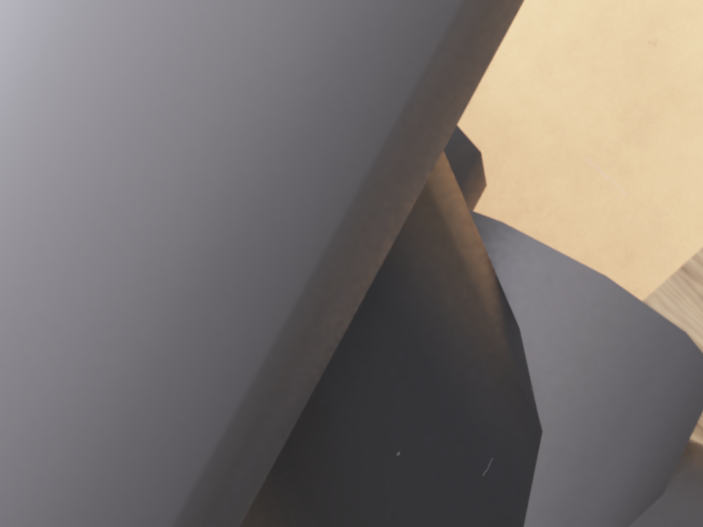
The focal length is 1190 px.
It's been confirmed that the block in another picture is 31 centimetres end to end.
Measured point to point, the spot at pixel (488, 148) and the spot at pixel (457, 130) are 16 centimetres apart.
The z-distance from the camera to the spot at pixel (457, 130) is 29 centimetres.
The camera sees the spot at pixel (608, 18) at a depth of 45 centimetres.
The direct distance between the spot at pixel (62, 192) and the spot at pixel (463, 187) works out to 20 centimetres.
